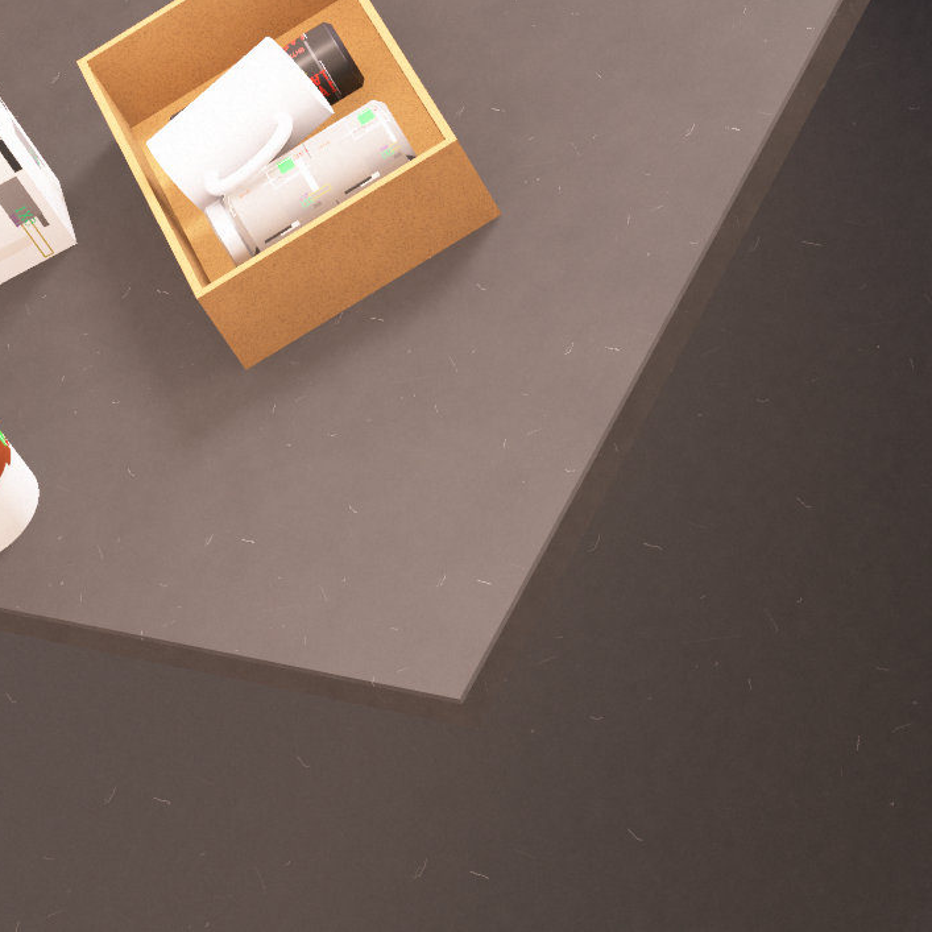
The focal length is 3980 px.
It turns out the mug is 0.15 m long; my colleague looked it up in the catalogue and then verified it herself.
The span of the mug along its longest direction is 0.15 m.
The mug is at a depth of 3.54 m.
